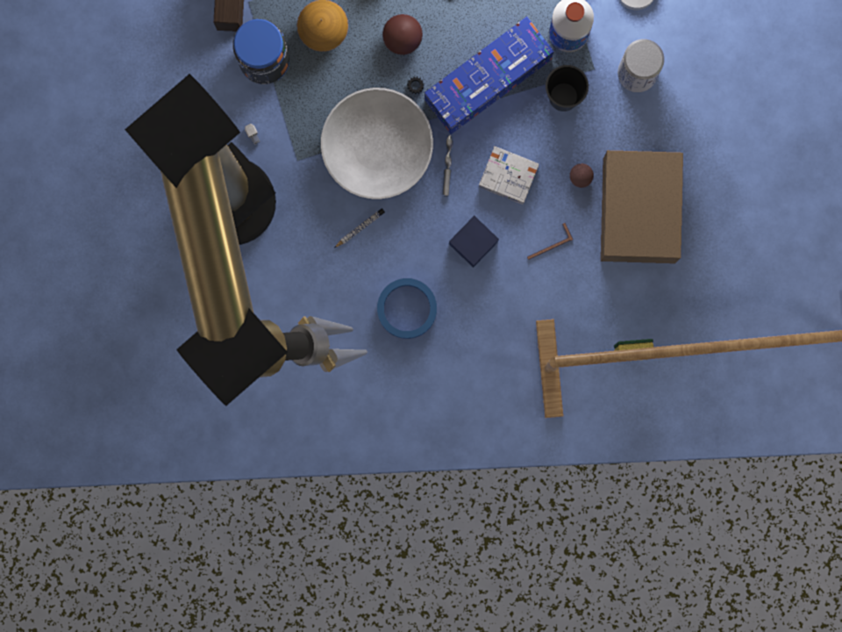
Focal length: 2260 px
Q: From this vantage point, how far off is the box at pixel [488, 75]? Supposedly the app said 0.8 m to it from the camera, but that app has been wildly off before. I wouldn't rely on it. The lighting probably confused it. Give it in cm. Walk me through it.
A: Actual span ~ 21.4 cm
Opposite edges: (436, 114), (541, 36)
Span in the image = sqrt((541 - 436)**2 + (114 - 36)**2) = 131 px
Depth = focal length * actual span / span in the image = 2260 * 21.4 / 131 = 369.2 cm
